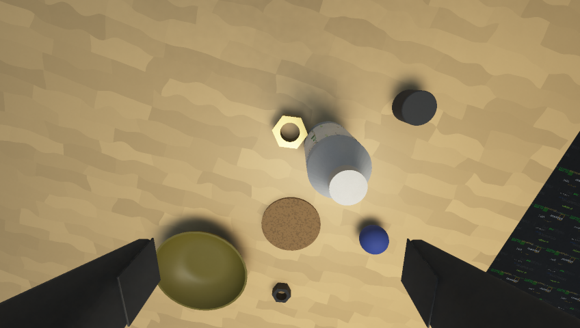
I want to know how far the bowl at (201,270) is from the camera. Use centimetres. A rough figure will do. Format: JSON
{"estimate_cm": 41}
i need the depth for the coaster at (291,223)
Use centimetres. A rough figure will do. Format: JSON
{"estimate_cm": 38}
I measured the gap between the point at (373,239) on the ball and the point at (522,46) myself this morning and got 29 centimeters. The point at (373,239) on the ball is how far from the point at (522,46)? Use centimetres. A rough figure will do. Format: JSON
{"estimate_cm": 29}
